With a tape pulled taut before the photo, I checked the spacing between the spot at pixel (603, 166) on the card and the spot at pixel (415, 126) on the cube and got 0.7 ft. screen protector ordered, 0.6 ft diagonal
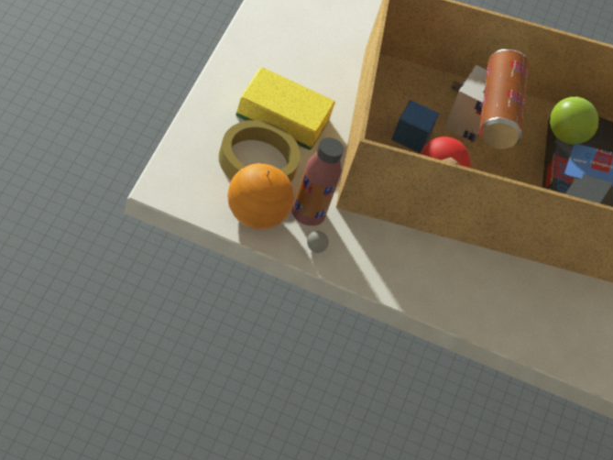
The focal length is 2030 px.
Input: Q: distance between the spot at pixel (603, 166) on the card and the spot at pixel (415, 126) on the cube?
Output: 0.7 ft
